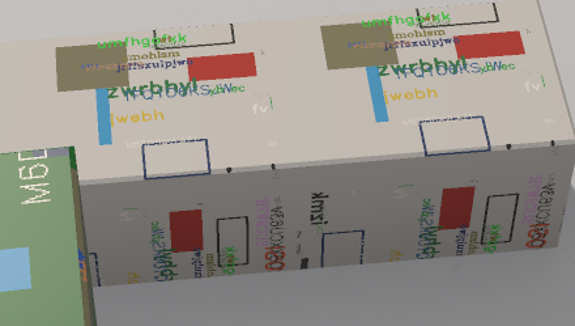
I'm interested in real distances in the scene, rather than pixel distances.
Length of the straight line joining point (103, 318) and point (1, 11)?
10.5 cm
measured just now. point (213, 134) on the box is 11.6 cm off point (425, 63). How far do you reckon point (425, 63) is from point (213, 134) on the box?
11.6 cm
